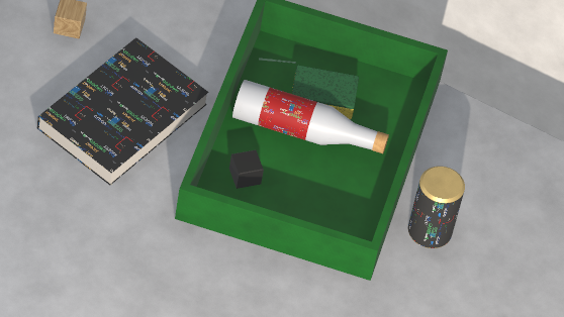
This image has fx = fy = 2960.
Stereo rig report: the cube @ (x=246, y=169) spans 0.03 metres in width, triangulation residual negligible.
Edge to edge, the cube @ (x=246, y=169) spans 0.03 metres.
